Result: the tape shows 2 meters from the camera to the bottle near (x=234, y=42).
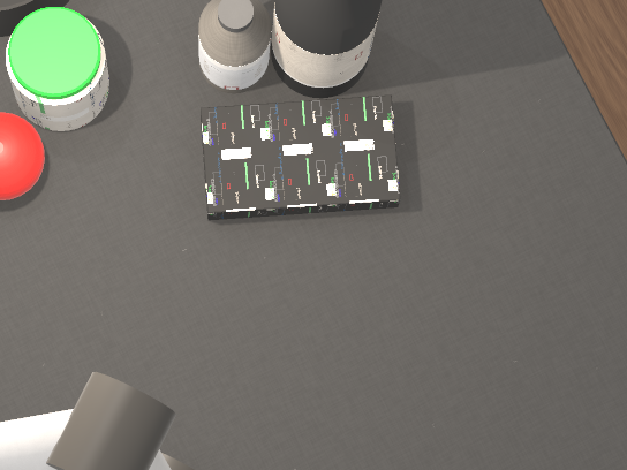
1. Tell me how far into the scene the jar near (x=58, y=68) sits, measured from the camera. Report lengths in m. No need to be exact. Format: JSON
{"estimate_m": 2}
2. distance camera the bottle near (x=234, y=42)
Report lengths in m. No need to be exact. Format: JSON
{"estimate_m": 2}
